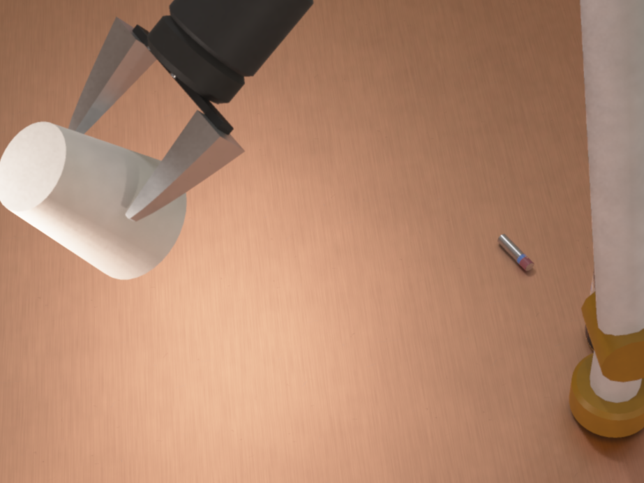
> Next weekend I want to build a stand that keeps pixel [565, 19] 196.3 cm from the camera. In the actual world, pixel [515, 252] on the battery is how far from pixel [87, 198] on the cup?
approx 56.9 cm
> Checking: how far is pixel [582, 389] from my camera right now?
About 129.3 cm.
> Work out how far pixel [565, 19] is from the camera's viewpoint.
The camera is 164.6 cm from pixel [565, 19].
